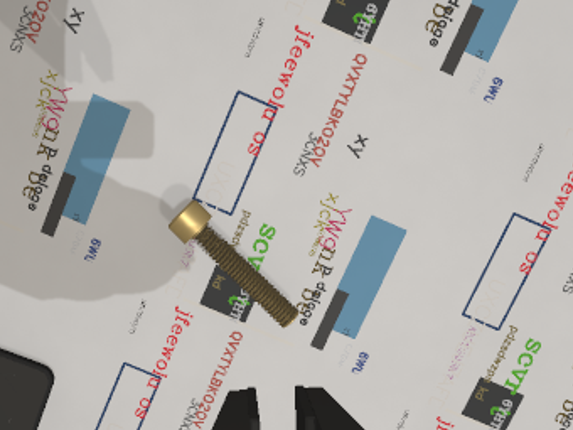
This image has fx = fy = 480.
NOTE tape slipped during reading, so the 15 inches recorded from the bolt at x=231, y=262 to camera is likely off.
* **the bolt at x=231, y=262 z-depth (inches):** 11.8
